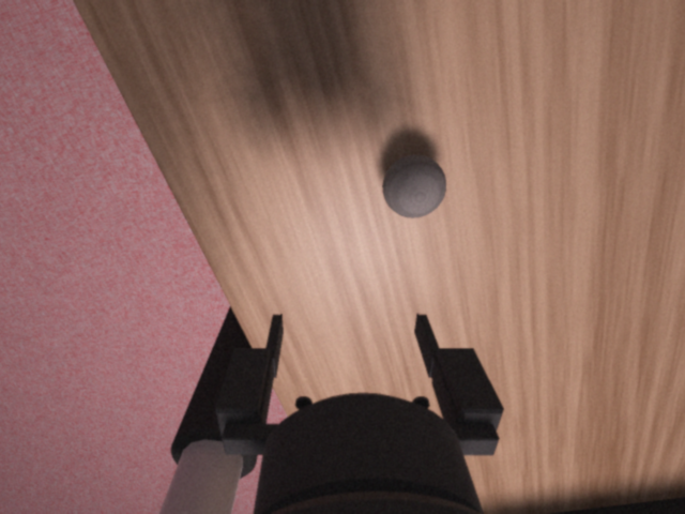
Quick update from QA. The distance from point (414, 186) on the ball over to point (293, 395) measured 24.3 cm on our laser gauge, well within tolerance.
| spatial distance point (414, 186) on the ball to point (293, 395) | 24.3 cm. |
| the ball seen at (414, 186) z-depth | 21.5 cm. |
